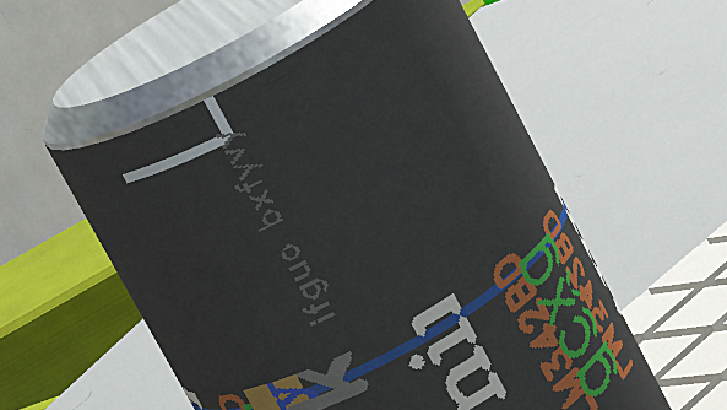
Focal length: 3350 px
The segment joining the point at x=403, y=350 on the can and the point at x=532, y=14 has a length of 52.1 centimetres.
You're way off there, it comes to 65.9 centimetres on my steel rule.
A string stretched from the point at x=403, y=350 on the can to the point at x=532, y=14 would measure 65.9 centimetres.
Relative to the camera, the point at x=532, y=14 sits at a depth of 127.1 centimetres.
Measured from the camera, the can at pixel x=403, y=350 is 62.2 centimetres away.
